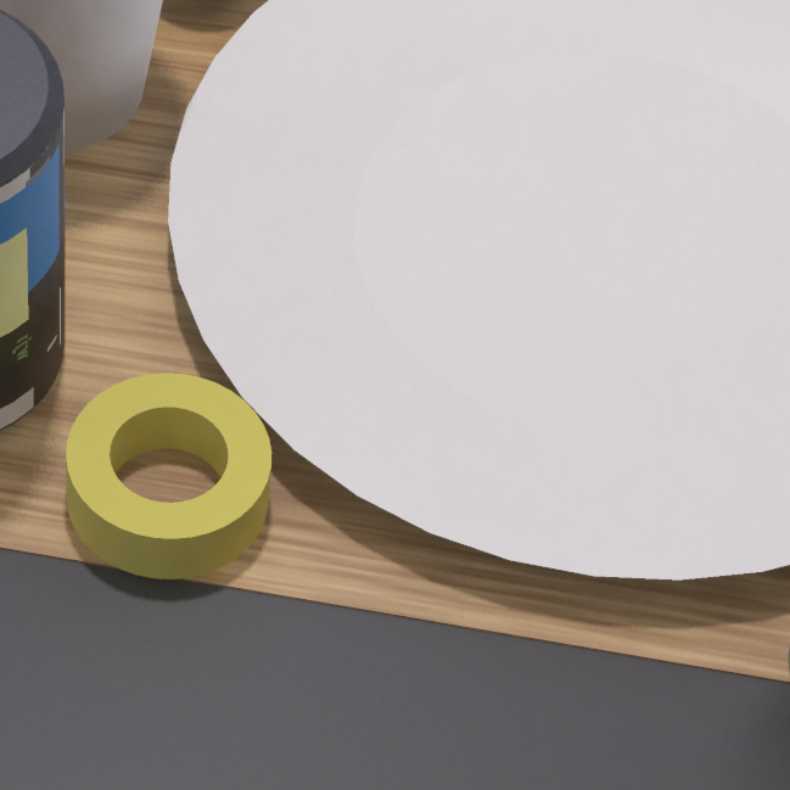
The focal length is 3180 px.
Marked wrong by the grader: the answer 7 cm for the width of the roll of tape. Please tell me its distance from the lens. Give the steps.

Actual size ≈ 5.5 cm
Edge pixels: (66, 475), (269, 475)
Size in the image = 269 − 66 = 203 px
Distance from the camera = focal length × actual size ÷ size in the image = 3180 × 5.5 ÷ 203 = 86.2 cm
